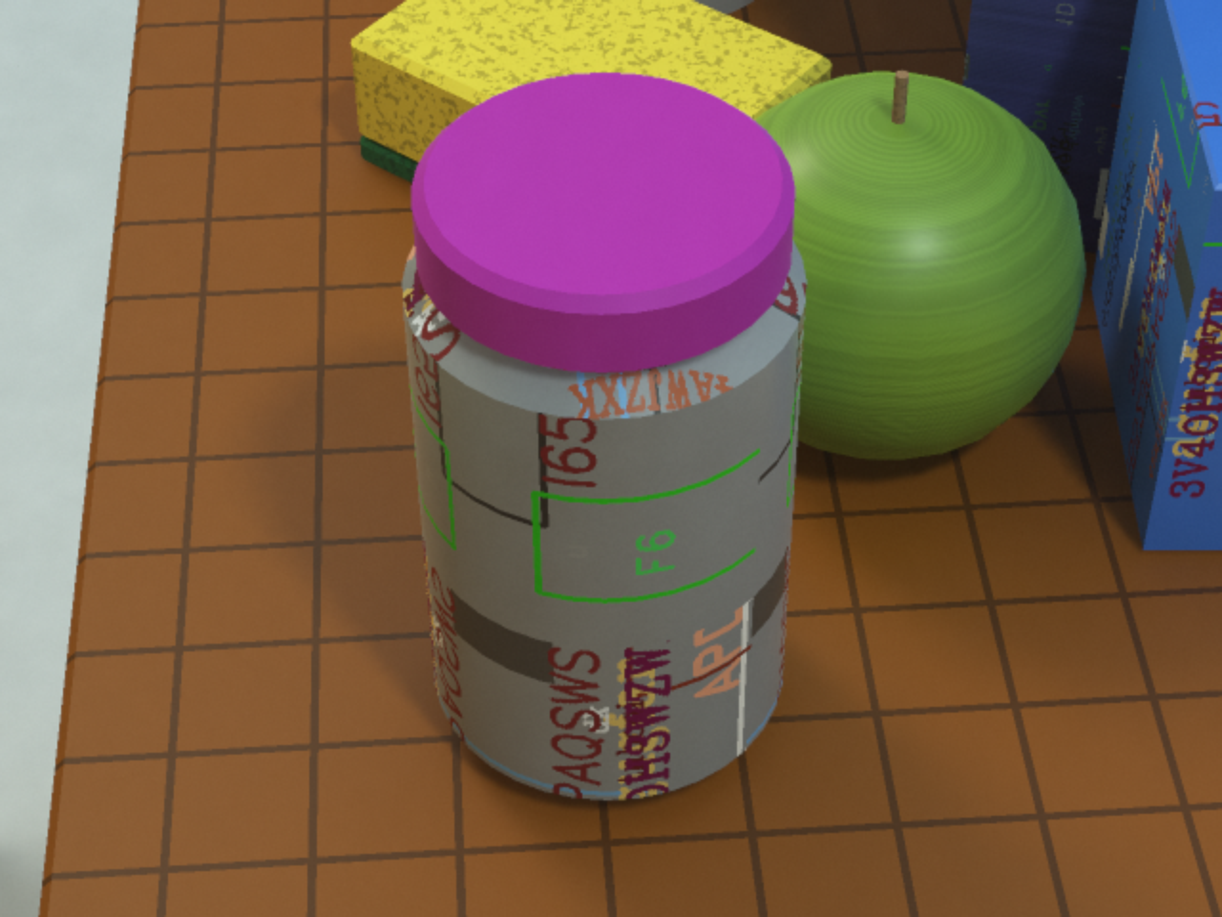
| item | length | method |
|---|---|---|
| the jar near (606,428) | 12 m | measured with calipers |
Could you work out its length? Roughly 12.3 centimetres. The 12 m figure must have the wrong number or unit.
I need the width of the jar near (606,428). 6 centimetres or so.
